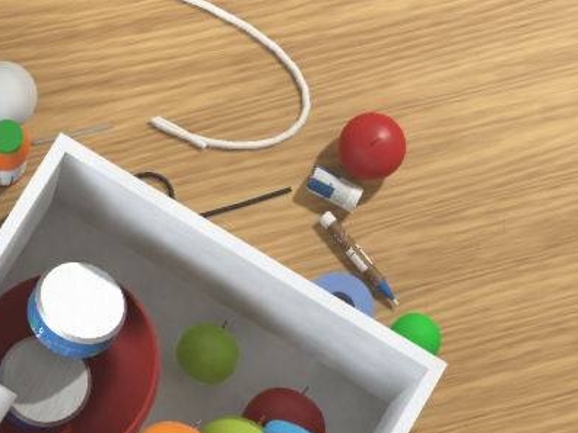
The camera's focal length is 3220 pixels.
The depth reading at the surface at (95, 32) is 3.1 m.
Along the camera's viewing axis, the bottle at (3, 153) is 2.95 m out.
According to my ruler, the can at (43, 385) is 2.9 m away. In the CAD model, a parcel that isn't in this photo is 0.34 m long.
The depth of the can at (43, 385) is 2.9 m.
